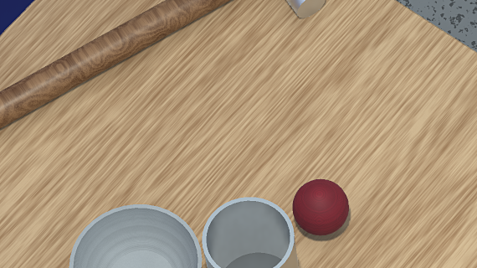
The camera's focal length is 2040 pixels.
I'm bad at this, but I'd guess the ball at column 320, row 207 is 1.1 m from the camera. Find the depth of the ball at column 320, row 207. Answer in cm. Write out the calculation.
Physical span ≈ 4.2 cm
Endpoints: (292, 207), (348, 207)
Span in the image = 348 - 292 = 56 px
Depth = focal length · physical span / span in the image = 2040 · 4.2 / 56 = 153.0 cm
